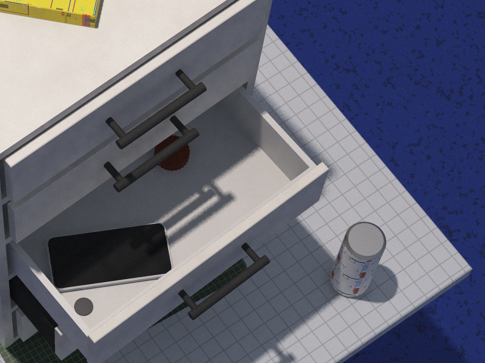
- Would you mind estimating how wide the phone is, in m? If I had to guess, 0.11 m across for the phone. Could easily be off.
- 0.07 m
